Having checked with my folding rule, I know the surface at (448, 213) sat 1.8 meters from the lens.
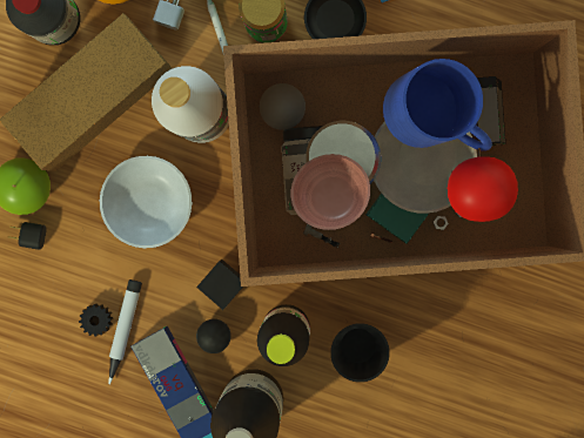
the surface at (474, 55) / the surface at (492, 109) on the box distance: 0.11 meters
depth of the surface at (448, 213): 1.8 meters
